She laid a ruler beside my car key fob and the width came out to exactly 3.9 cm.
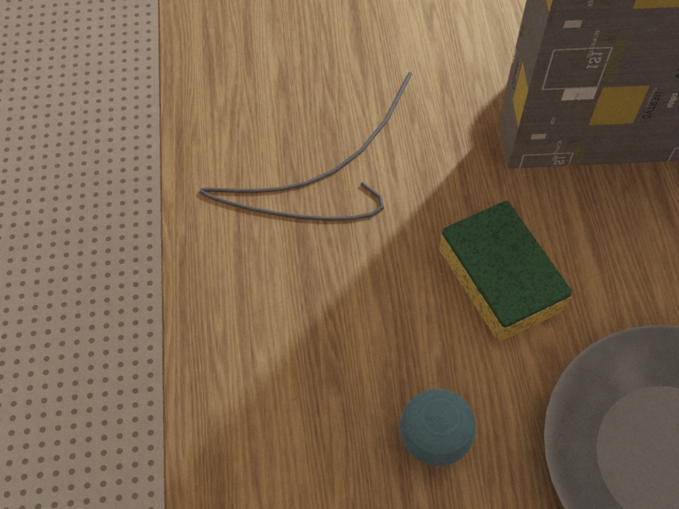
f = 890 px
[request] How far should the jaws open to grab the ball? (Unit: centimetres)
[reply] 5.5
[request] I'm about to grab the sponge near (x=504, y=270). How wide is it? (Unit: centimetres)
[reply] 7.1
